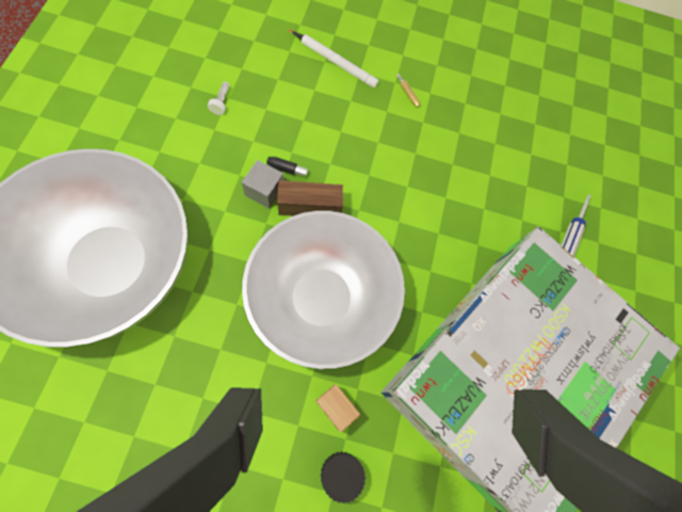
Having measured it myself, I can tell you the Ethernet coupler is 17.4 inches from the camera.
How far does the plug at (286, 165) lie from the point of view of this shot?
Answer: 18.7 inches
